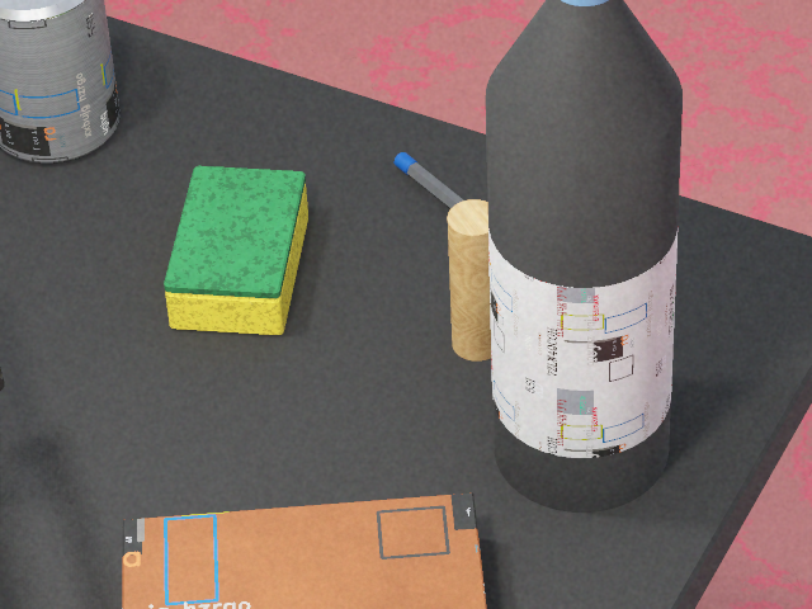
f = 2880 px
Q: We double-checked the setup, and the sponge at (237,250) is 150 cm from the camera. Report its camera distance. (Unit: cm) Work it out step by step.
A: Distance ~ 150.0 cm (as stated)
Answer: 150.0 cm
